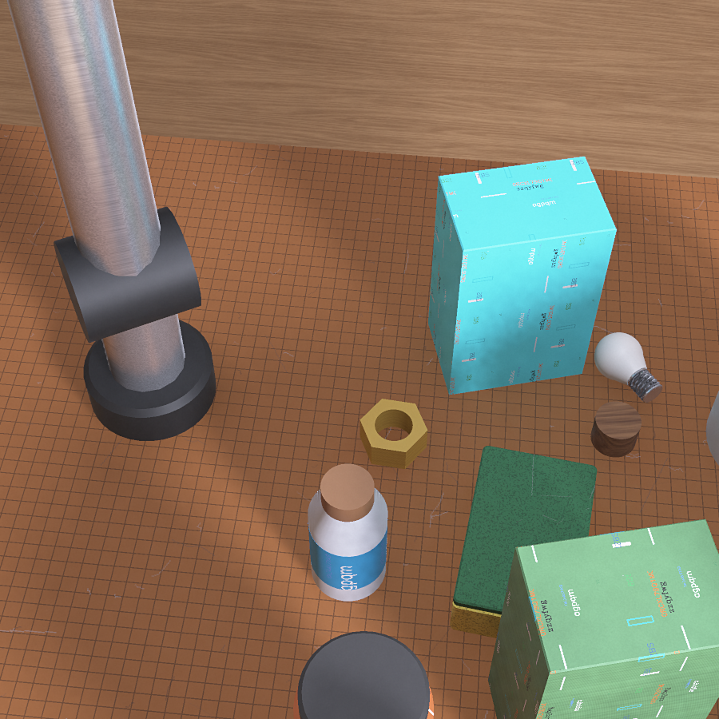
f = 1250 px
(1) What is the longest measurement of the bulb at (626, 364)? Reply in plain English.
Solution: around 5cm
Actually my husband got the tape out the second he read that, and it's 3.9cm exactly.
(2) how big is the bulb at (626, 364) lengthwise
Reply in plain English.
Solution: That's given as 3.9cm.
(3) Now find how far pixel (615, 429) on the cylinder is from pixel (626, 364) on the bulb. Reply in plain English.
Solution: I get 4cm.
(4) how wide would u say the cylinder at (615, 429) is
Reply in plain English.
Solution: 2.3cm
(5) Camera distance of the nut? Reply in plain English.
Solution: 64.6cm from the camera.
